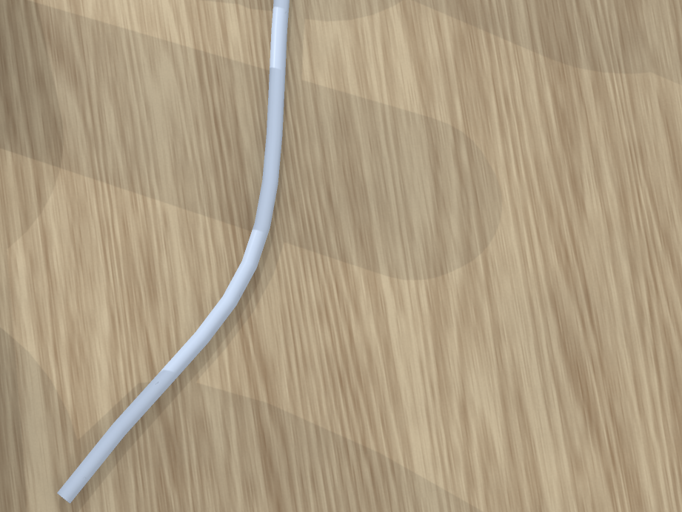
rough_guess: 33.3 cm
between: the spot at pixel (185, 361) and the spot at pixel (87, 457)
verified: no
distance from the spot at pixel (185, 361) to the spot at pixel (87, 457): 4.7 cm.
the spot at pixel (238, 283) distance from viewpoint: 84.3 cm.
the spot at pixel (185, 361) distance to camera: 83.8 cm.
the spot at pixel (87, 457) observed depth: 83.1 cm.
